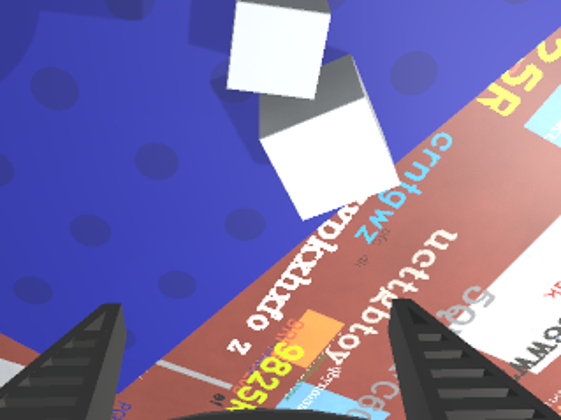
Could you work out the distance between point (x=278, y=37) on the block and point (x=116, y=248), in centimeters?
16.1
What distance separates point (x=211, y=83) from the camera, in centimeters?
28.1
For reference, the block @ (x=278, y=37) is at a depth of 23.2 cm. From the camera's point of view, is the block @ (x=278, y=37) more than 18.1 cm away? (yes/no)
Yes
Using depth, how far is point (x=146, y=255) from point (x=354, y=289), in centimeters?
11.8
